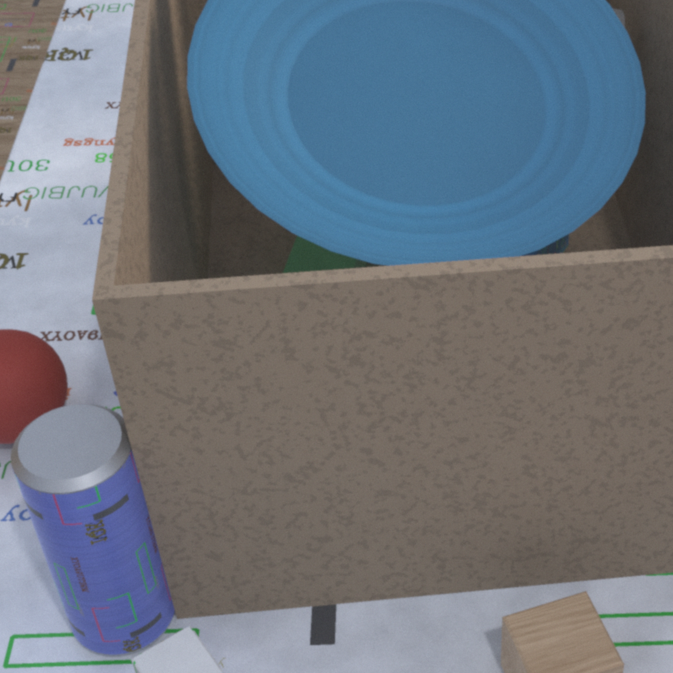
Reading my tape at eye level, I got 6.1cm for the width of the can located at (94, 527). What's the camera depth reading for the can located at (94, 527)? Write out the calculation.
True size = 6.1 cm (your figure)
Edge pixels: (41, 544), (149, 516)
Size in pixels = √((149 - 41)² + (544 - 516)²) = 112 px
Focal length ≈ 1310 px
Distance = focal length × true size / size in pixels = 1310 × 6.1 / 112 = 71.3 cm
